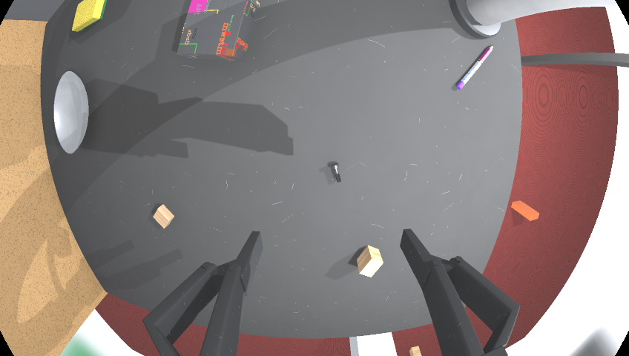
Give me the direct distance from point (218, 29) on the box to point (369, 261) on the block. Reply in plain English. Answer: It comes to 14 inches.
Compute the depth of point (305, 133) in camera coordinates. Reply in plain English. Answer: Estimated at 10 inches.
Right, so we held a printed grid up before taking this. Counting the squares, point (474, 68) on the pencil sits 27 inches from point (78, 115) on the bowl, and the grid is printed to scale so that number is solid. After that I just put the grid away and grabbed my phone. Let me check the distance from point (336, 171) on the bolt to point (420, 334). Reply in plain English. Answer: 87 inches
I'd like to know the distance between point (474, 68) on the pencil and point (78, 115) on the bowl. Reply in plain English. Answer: 27 inches, as you mentioned.
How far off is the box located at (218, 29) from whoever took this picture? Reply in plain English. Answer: The camera is 7 inches from the box located at (218, 29).
